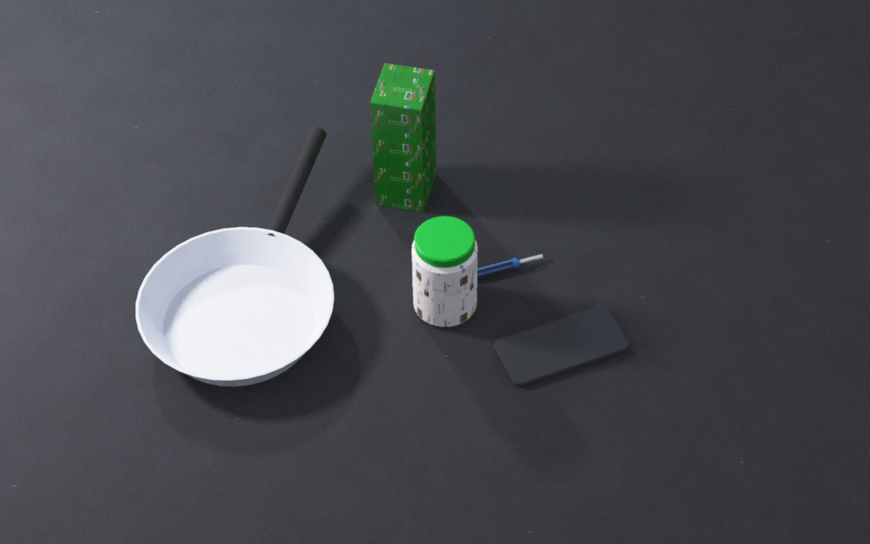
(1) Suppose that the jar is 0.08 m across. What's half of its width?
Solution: 0.04 m
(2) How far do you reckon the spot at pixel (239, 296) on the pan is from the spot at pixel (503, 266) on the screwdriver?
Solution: 0.35 m
